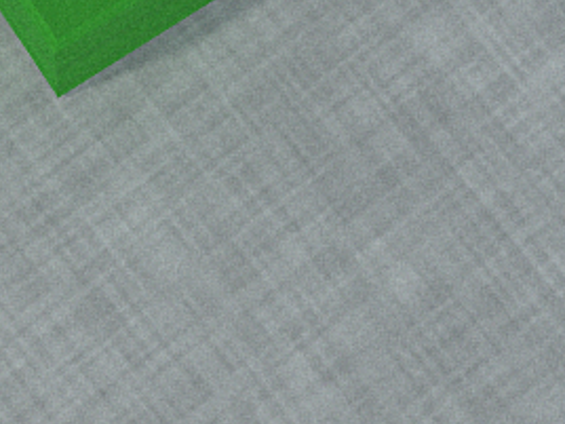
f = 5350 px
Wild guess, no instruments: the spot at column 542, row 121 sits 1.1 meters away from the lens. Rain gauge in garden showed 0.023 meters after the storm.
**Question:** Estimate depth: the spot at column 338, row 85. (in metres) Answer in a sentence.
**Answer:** The spot at column 338, row 85 has a depth from the camera of 0.861 meters.

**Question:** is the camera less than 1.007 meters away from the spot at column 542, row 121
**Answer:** yes

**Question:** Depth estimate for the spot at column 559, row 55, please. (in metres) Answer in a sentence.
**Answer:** Measured from the camera, the spot at column 559, row 55 is 0.863 meters away.

